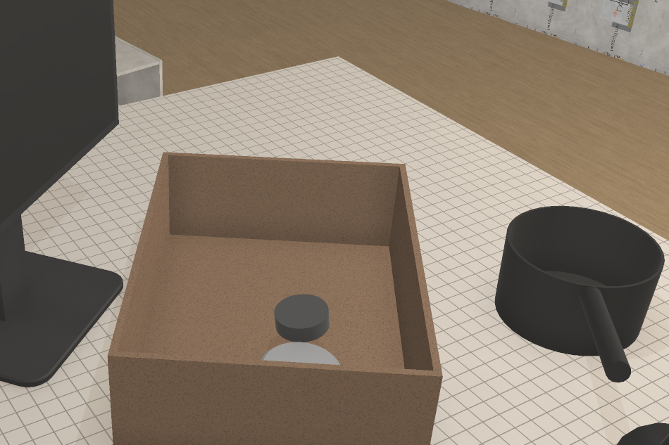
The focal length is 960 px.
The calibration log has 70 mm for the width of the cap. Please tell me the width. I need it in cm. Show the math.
Actual size ≈ 7.0 cm (your figure)
There's nothing to calculate: the width is 7.0 cm.
